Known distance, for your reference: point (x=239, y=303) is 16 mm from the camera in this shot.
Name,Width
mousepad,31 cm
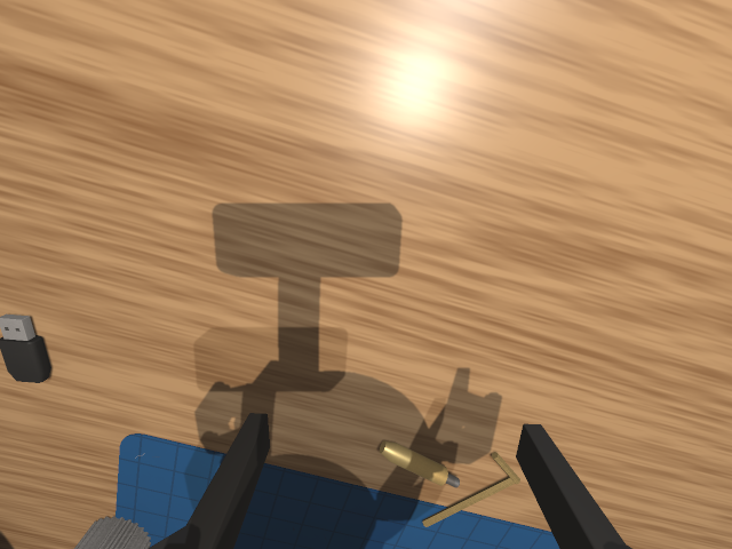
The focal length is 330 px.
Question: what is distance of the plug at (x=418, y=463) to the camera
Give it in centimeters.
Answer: 18.7 cm.

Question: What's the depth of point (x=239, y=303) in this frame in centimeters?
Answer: It looks closer to 16.5 cm, so I'd double-check that 16 mm.

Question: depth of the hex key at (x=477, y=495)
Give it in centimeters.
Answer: 20.2 cm.

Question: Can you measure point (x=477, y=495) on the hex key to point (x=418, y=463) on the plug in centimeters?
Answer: 5 cm.

